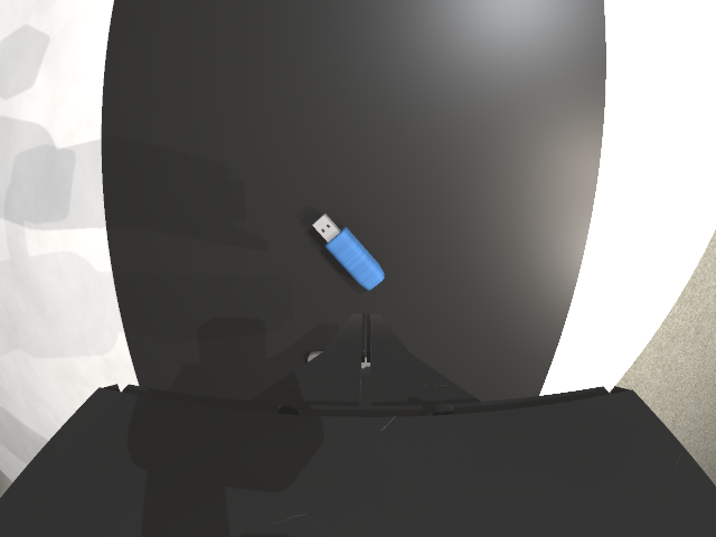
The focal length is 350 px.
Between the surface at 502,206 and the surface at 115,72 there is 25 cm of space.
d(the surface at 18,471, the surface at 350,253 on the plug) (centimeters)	85
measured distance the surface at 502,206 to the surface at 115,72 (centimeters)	25
